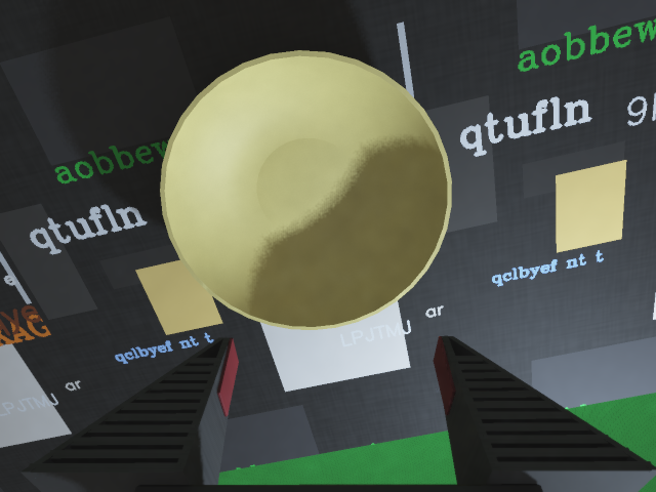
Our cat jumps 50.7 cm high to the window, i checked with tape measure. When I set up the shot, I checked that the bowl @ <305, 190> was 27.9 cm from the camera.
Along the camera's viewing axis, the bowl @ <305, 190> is 27.9 cm out.
